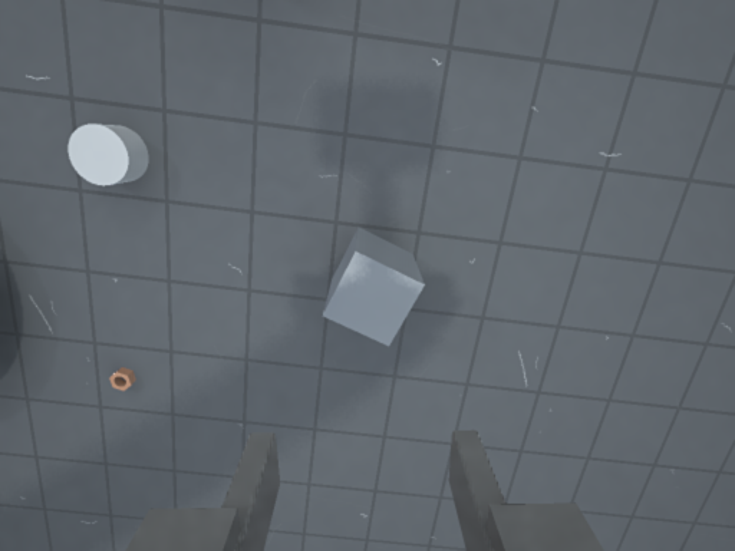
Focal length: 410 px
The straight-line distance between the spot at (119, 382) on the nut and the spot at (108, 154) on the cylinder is 156 millimetres.
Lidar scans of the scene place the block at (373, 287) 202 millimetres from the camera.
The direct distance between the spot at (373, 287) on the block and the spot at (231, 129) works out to 124 millimetres.
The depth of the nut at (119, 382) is 282 millimetres.
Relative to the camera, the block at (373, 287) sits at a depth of 202 millimetres.
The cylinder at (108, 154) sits 217 millimetres from the camera.
